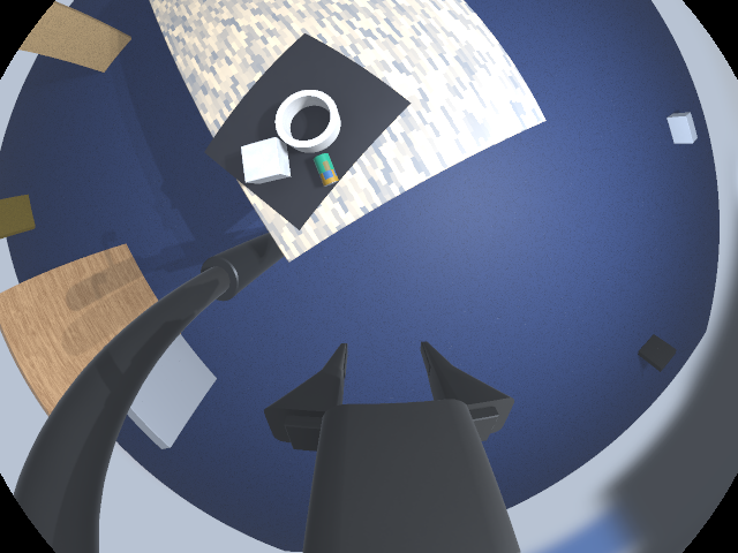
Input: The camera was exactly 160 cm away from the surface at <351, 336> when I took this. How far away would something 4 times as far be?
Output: That would be 640 cm.
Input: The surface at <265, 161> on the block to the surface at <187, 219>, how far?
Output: 135 cm
